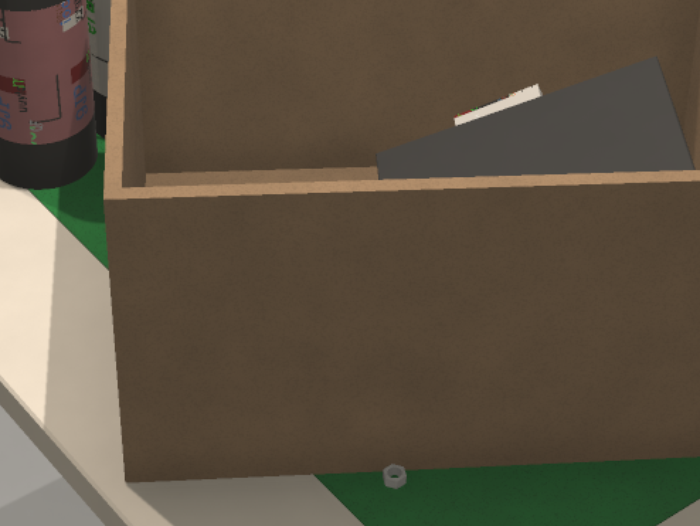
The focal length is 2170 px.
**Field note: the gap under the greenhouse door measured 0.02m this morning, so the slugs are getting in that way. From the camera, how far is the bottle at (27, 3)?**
Somewhere near 1.42m.

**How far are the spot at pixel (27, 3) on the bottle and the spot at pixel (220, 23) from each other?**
Around 0.13m.

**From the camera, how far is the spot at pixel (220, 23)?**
The camera is 1.45m from the spot at pixel (220, 23).

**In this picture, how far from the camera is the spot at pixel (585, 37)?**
Roughly 1.48m.

